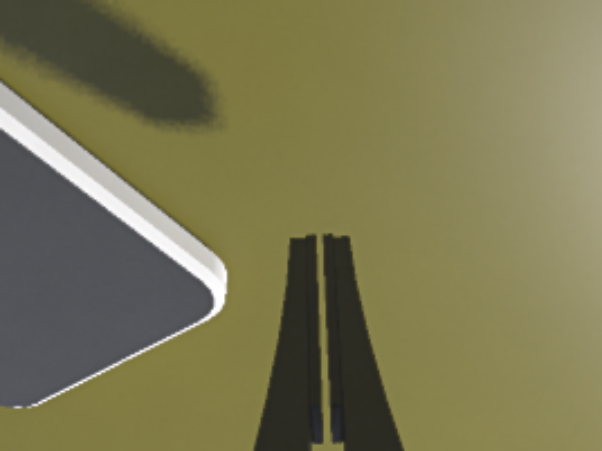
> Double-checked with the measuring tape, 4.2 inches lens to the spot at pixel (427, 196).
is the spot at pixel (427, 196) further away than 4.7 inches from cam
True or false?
False.
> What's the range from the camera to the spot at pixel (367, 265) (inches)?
4.7 inches from the camera.
